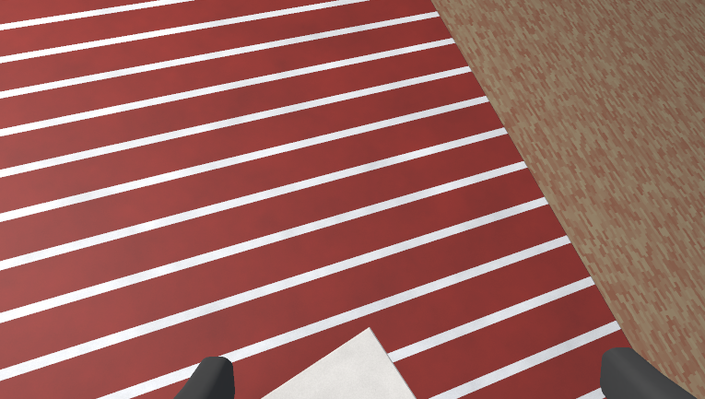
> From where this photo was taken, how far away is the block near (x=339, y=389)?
0.295 metres.
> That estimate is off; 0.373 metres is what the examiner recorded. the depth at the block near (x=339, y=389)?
0.373 metres.
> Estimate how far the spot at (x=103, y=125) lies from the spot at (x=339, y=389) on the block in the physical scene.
0.405 metres.
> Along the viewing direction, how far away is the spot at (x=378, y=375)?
0.381 metres.
